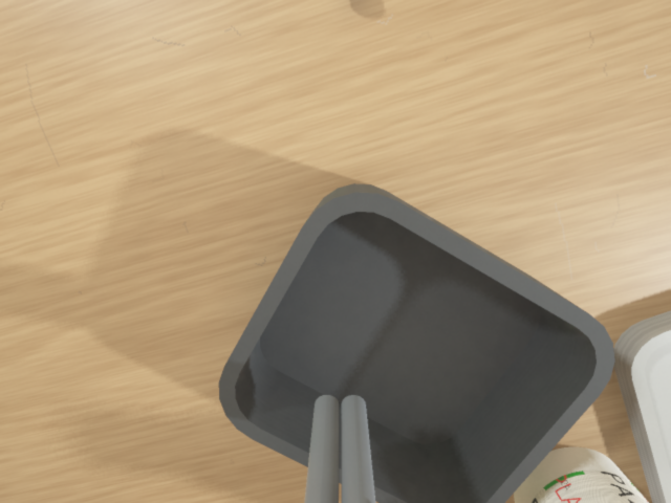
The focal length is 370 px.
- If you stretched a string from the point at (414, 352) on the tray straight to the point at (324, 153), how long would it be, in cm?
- 10.4 centimetres
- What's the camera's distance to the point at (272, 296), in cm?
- 13.3 centimetres
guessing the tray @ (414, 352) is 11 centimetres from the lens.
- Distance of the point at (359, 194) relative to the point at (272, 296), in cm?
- 4.7 centimetres
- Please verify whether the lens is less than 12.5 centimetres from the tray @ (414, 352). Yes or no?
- no
